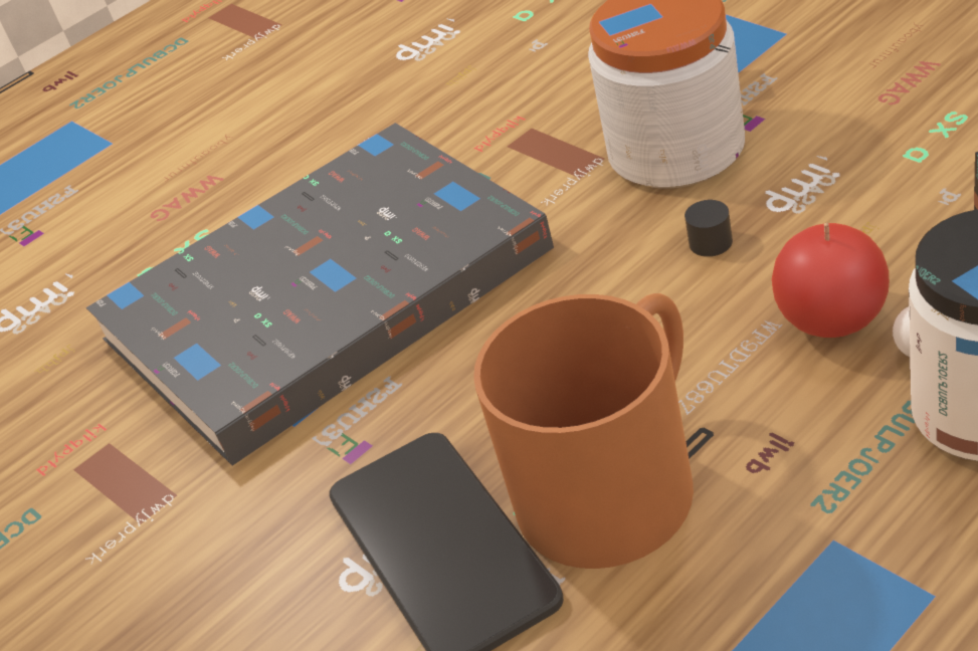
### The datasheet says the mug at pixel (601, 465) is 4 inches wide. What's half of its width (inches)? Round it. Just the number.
2

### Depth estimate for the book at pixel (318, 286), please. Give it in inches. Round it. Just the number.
38

